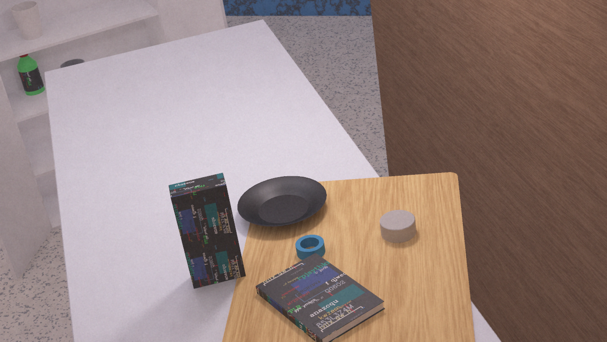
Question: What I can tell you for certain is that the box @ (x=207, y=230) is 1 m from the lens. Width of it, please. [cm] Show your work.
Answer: Distance = 100.0 cm, as given
Edge pixels: (180, 237), (234, 224)
Span in the image = √((234 − 180)² + (237 − 224)²) = 56 px
Focal length ≈ 920 px
True span = distance × span in the image ÷ focal length = 100.0 × 56 ÷ 920 = 6.1 cm
